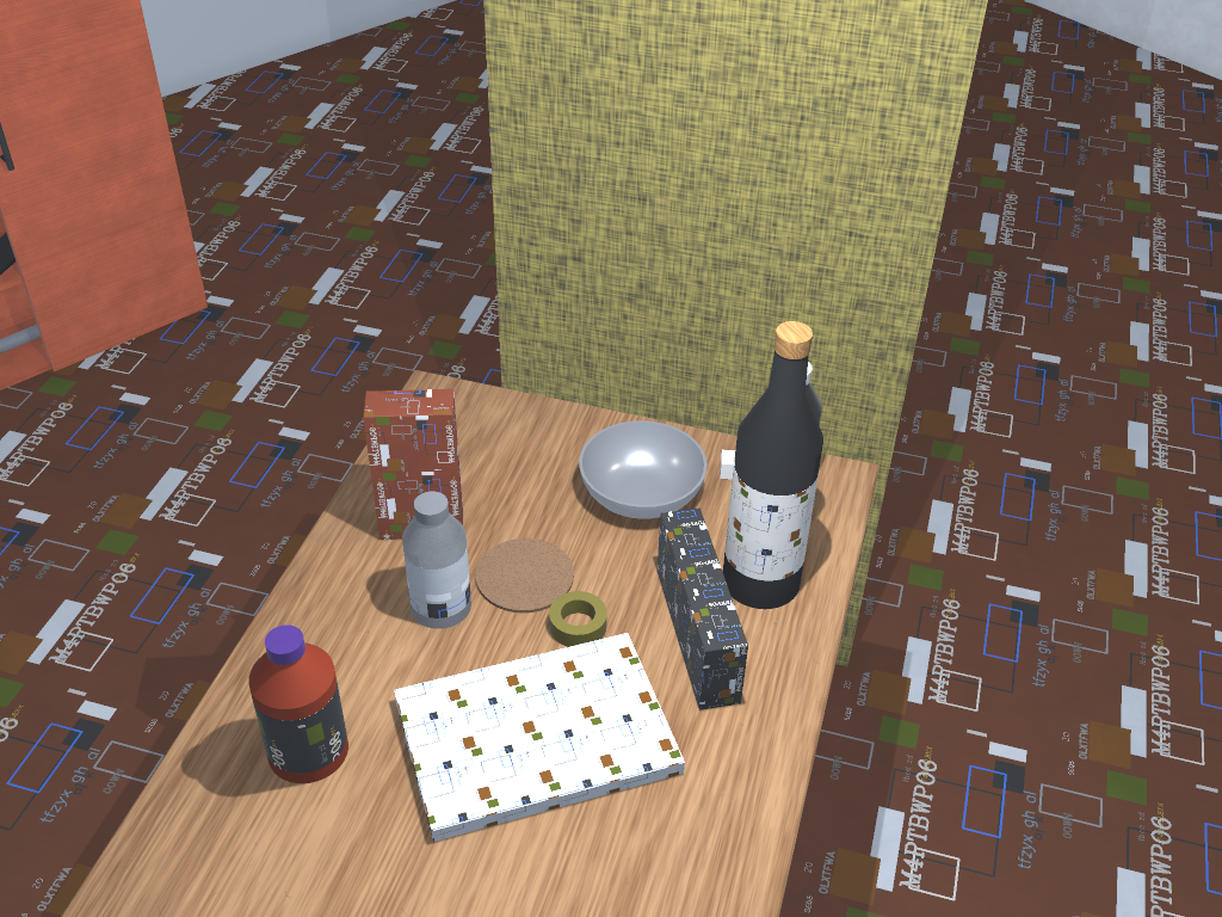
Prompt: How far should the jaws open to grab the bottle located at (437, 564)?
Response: Approximately 5.5 centimeters.

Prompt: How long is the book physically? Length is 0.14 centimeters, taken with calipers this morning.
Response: I think there's been a mix-up: it looks like 21.7 centimeters, not 0.14 centimeters.

